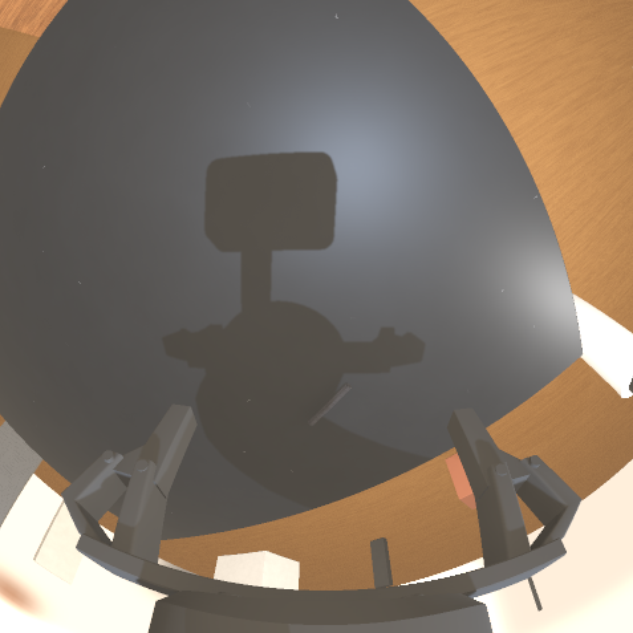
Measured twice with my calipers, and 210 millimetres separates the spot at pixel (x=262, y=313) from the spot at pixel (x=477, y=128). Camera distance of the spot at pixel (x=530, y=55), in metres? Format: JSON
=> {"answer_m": 0.519}
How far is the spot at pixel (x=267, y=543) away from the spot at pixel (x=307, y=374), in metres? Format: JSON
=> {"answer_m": 2.577}
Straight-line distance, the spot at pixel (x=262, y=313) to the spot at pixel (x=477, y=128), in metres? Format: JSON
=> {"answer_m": 0.21}
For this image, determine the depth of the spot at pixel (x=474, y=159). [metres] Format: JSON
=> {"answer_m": 0.162}
